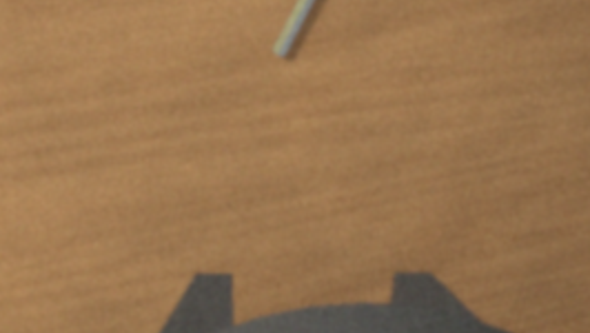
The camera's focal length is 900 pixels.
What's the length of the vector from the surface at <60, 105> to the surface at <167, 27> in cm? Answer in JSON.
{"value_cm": 4.7}

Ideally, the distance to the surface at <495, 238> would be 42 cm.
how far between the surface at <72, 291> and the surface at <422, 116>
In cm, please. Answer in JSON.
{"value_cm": 16.4}

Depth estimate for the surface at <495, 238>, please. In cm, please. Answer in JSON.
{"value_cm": 45.4}

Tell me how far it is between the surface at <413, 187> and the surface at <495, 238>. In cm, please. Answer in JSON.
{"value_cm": 6.8}

